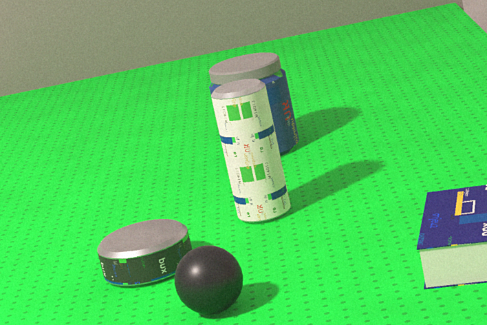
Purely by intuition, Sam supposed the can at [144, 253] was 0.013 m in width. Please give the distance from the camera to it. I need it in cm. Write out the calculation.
Real size ~ 8.3 cm
Edge pixels: (100, 264), (190, 242)
Apparent size = sqrt((190 - 100)**2 + (264 - 242)**2) = 93 px
Focal length ~ 1290 px
Distance from the camera = focal length * real size / apparent size = 1290 * 8.3 / 93 = 115.1 cm
